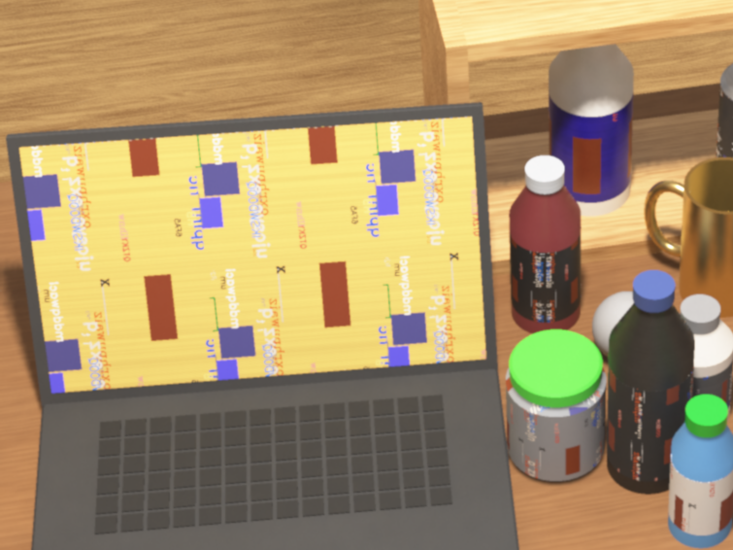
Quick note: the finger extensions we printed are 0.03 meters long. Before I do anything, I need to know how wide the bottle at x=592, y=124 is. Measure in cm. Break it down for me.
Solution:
Distance from the camera ≈ 189.6 cm
Edges: (549, 130), (631, 130)
Size in the image = 631 - 549 = 82 px
Focal length ≈ 2310 px
True size = distance from the camera * size in the image / focal length = 189.6 * 82 / 2310 = 6.7 cm
